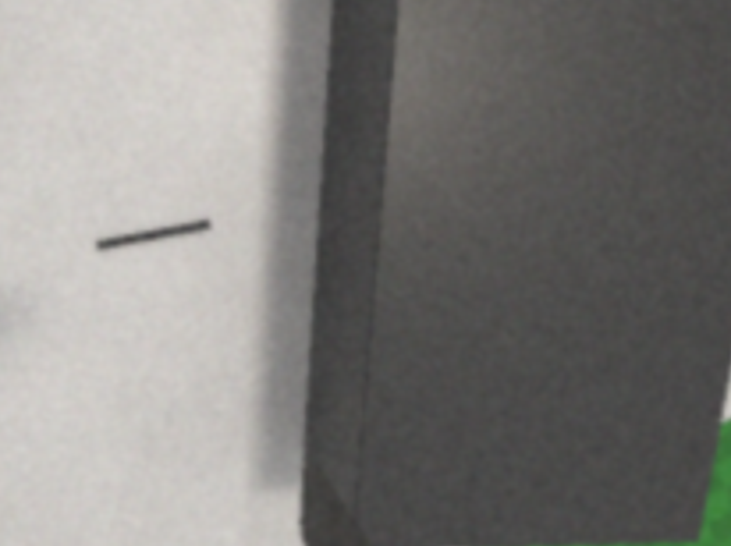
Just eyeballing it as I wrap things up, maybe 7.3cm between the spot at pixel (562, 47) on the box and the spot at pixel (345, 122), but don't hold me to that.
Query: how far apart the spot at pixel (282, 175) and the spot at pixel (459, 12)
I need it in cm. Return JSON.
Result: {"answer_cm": 7.3}
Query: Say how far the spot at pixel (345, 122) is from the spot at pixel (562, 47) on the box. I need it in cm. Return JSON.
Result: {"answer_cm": 5.4}
